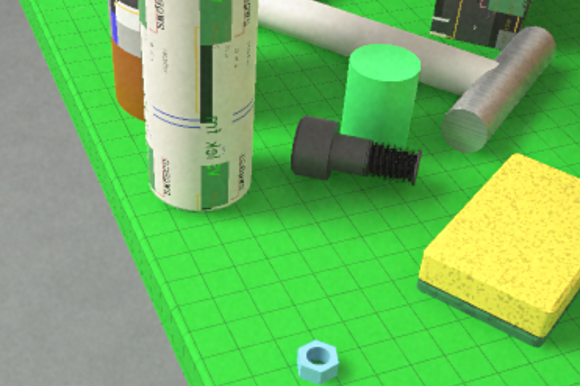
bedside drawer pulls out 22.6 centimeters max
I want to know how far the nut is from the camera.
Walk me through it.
Real size ≈ 1.7 cm
Opposite edges: (297, 362), (336, 362)
Size in the image = 336 - 297 = 39 px
Focal length ≈ 920 px
Distance = focal length * real size / size in the image = 920 * 1.7 / 39 = 40.1 cm
